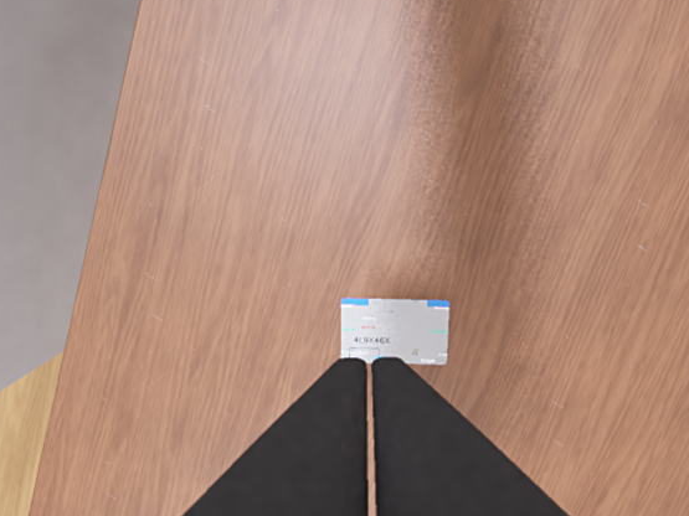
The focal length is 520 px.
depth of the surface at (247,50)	38cm
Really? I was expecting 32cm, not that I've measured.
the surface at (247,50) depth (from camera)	38cm
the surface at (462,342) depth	42cm
